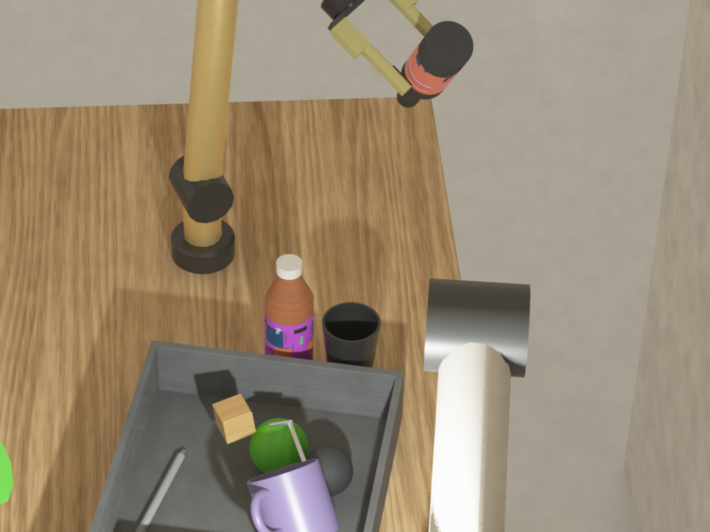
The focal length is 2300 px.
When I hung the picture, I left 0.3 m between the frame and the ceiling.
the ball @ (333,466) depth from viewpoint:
2.6 m
